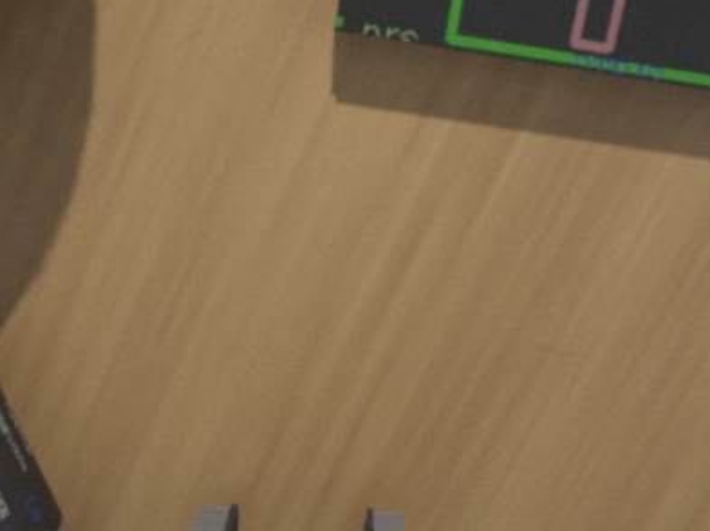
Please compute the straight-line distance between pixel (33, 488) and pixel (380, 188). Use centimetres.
8

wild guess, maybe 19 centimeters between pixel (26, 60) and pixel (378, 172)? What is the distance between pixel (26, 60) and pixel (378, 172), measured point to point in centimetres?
6.4

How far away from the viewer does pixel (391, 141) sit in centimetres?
13.4

